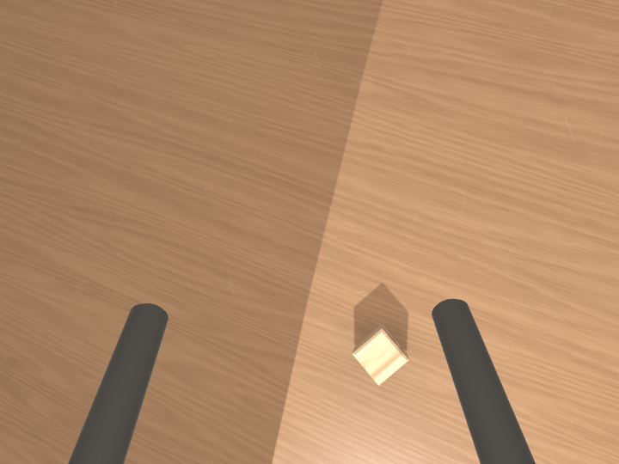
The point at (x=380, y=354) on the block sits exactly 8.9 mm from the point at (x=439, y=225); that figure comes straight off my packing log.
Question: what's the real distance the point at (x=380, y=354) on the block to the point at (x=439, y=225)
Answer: It looks closer to 8.9 cm, so I'd double-check that 8.9 mm.

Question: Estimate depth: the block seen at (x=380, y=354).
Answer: 23.7 cm.

